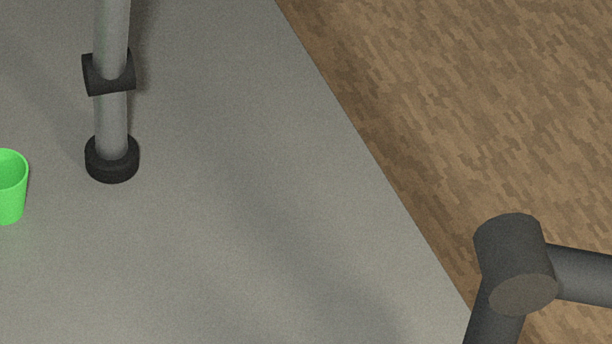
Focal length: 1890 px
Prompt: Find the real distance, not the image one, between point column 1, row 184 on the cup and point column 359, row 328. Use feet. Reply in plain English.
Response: The distance from point column 1, row 184 on the cup to point column 359, row 328 is 1.7 feet.

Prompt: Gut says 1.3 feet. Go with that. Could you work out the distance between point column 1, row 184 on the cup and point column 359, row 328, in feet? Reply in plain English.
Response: Point column 1, row 184 on the cup and point column 359, row 328 are 1.7 feet apart.

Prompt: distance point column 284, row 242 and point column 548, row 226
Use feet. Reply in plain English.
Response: A straight line from point column 284, row 242 to point column 548, row 226 would be 3.3 feet long.

